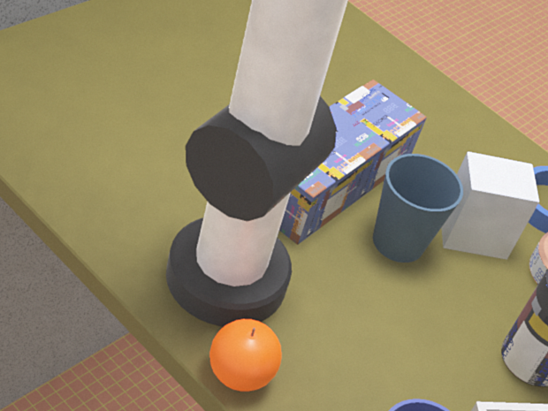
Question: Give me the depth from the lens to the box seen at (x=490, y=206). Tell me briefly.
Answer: Estimated at 103.7 cm.

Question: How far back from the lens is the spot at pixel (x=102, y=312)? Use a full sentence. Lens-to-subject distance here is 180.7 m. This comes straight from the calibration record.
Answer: About 180.7 cm, going by the photo. Is 180.7 m a typo?

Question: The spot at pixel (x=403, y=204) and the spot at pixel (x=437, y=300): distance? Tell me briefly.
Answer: Straight line: 11.4 cm.

